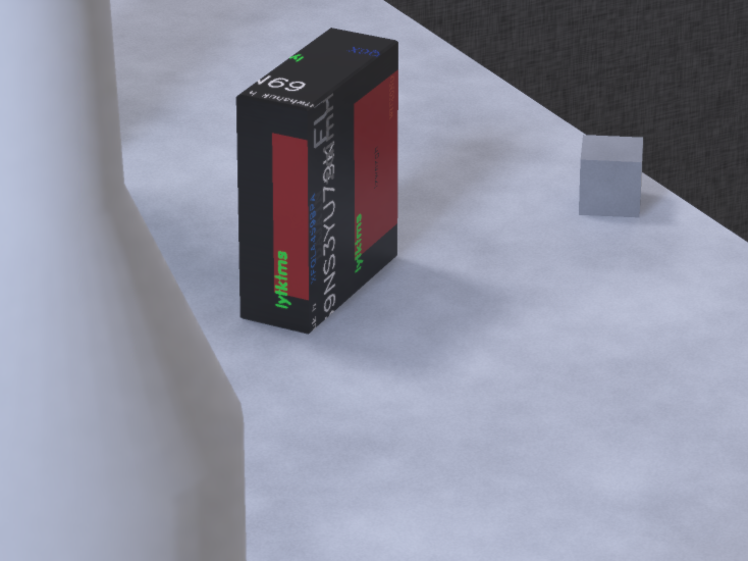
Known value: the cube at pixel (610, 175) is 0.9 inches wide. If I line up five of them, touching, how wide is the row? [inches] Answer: 4.5 inches
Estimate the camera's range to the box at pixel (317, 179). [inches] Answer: 42.3 inches
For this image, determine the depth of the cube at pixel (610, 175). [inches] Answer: 46.3 inches
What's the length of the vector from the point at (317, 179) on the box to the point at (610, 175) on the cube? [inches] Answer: 5.8 inches
